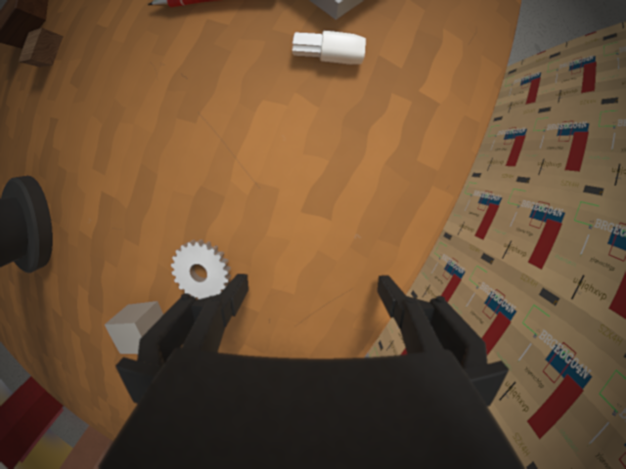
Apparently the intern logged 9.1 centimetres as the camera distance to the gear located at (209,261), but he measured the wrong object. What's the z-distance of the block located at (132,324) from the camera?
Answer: 13.1 centimetres.
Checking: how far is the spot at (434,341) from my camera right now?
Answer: 8 centimetres.
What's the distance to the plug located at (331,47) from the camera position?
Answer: 11.2 centimetres.
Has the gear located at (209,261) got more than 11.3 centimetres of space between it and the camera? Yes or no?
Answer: Yes.
